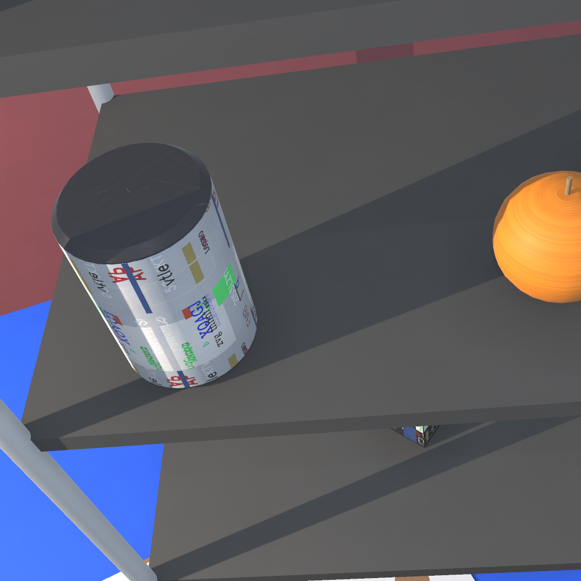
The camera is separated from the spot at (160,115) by 0.562 metres.
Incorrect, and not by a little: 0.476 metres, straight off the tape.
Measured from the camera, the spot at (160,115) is 0.476 metres away.
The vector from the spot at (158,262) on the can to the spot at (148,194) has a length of 0.028 metres.
